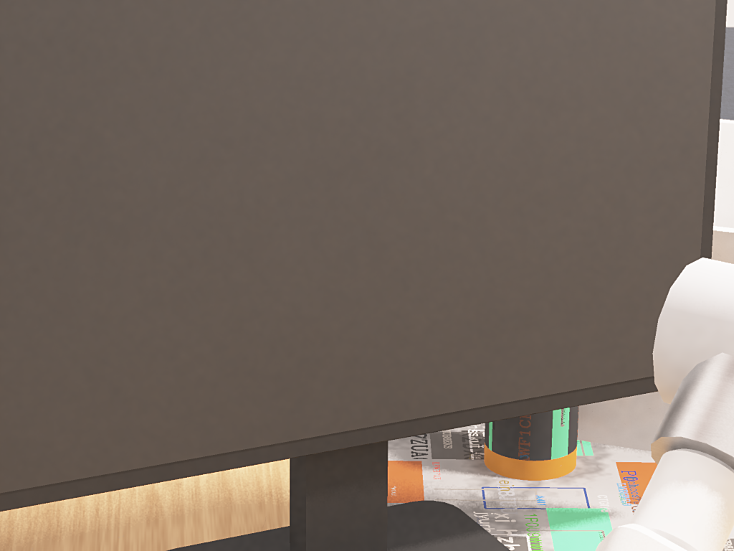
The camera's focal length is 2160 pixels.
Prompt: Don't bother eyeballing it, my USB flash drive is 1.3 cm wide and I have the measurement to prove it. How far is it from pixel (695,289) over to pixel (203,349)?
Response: 33.5 cm

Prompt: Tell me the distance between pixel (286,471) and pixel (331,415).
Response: 23.3 cm

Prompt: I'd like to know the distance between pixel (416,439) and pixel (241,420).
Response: 32.4 cm

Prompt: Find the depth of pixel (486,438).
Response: 151 cm

